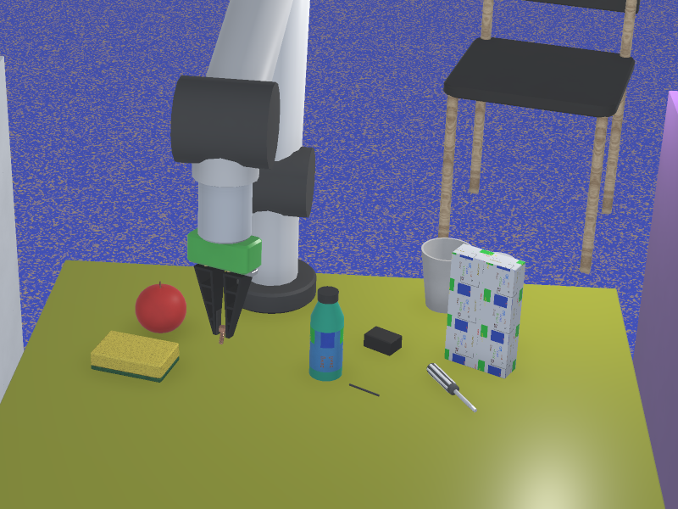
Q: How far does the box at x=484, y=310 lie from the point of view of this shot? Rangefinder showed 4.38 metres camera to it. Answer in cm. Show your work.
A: Depth ≈ 438.0 cm, as given
Answer: 438.0 cm
